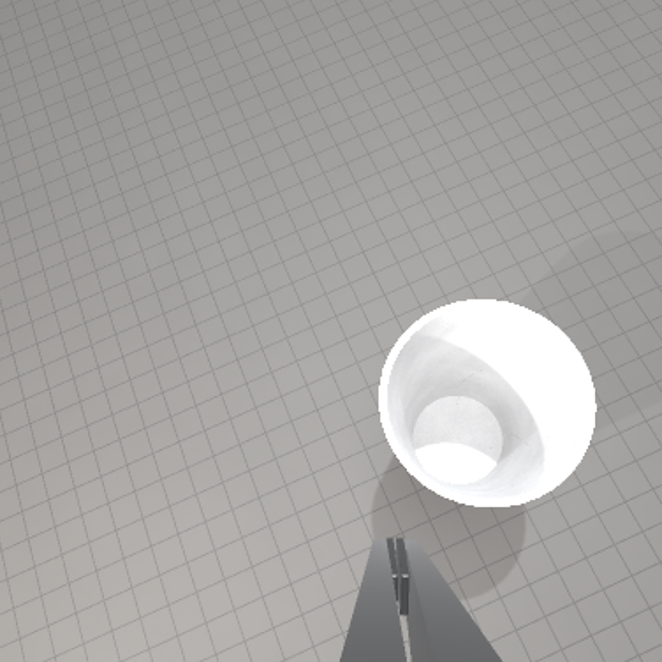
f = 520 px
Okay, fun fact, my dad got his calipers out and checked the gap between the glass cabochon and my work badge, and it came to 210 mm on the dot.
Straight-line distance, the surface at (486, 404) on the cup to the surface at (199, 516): 185 mm.
